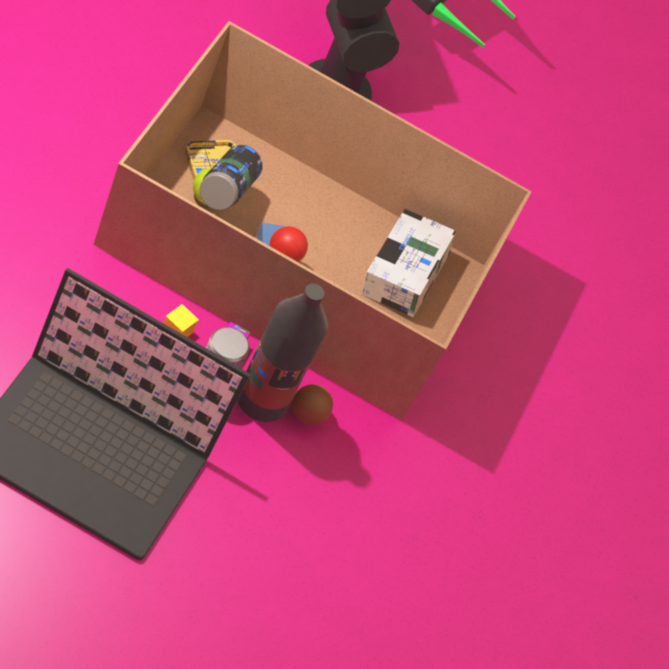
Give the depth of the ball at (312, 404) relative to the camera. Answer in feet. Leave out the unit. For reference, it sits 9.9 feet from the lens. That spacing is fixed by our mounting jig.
9.9
